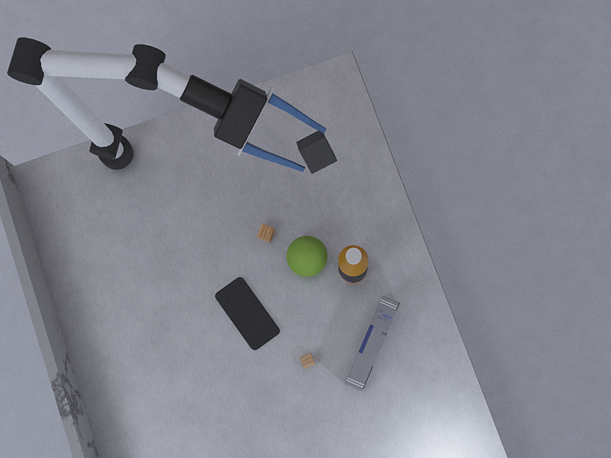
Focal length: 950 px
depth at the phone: 1.94 meters.
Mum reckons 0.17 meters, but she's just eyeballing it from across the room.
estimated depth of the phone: 1.94 meters.
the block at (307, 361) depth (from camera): 1.91 meters.
